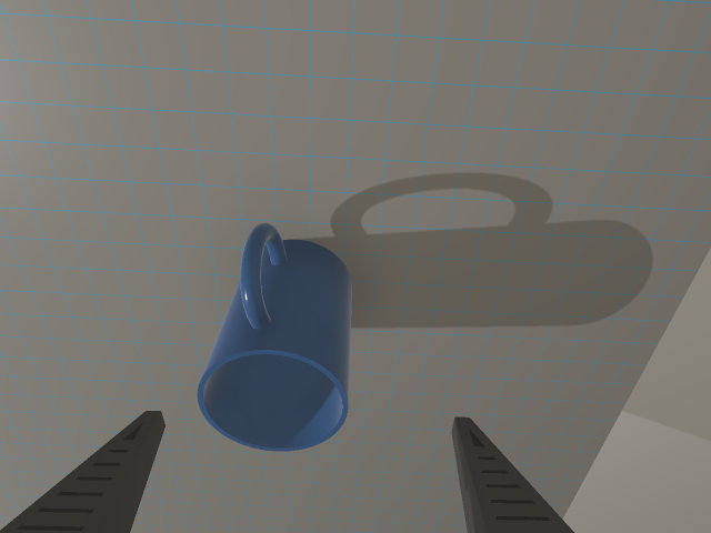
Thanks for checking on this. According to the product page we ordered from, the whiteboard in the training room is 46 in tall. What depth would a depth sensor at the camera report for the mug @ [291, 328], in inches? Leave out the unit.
9
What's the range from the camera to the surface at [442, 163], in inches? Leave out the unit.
11
